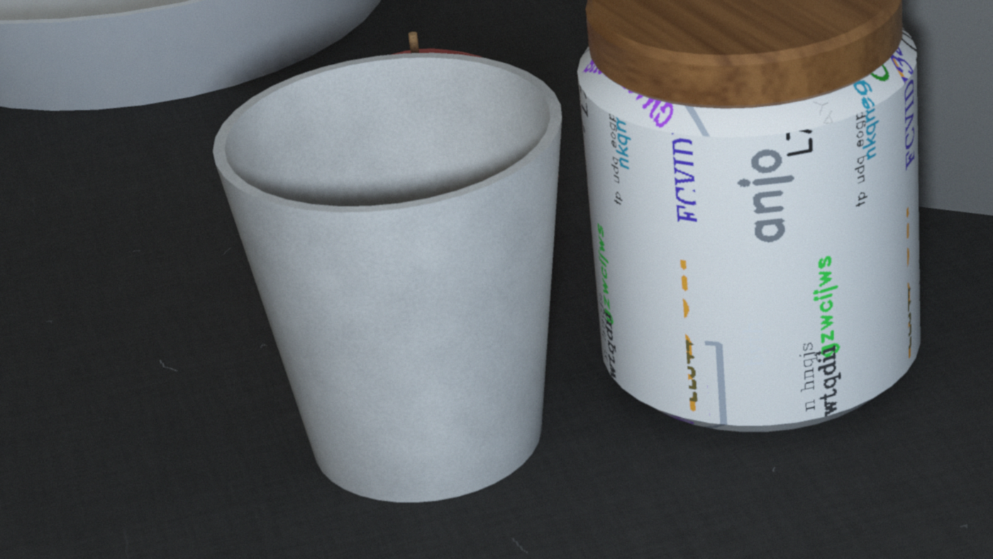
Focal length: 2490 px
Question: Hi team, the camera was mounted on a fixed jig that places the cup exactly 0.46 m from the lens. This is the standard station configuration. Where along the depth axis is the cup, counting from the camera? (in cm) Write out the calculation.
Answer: Depth ≈ 46.0 cm, as given
No estimate is needed, so the answer is 46.0 cm.
